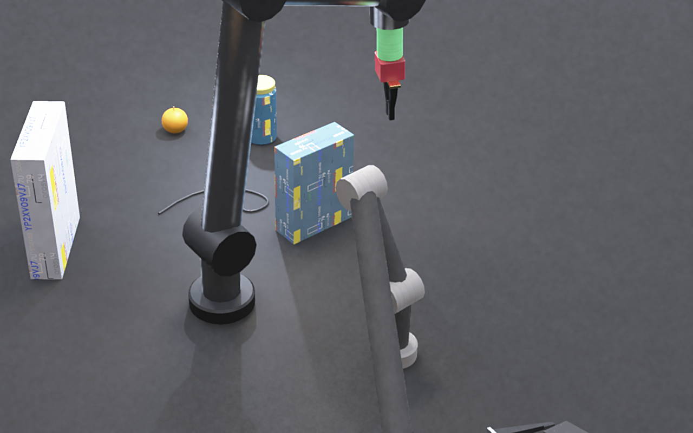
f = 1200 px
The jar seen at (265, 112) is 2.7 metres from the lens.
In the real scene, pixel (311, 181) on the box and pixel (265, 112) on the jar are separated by 0.36 metres, point to point.
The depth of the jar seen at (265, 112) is 2.7 metres.
